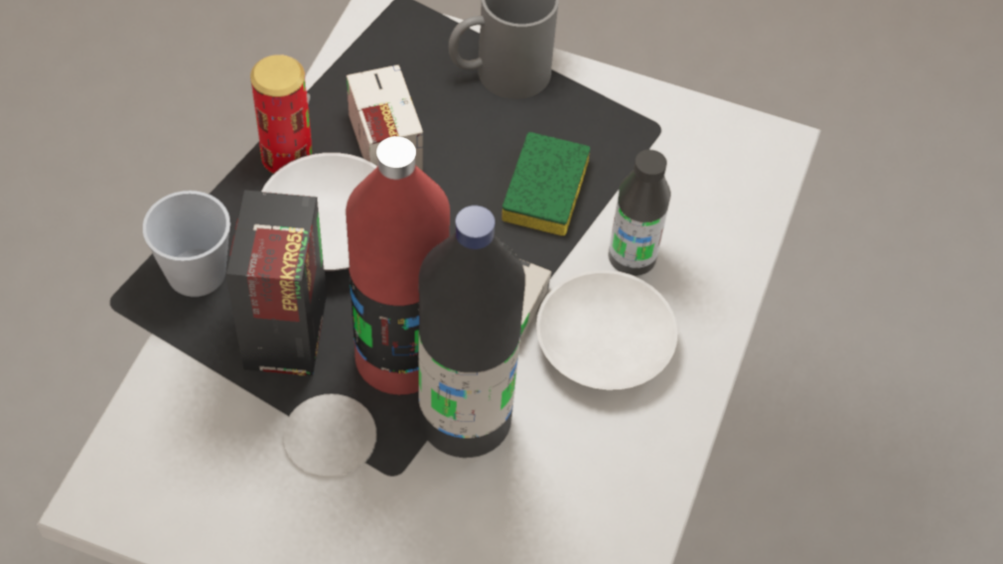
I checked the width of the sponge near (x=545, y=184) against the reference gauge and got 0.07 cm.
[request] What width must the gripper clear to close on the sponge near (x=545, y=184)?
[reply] I think there's been a mix-up: it looks like 0.07 meters, not 0.07 cm.
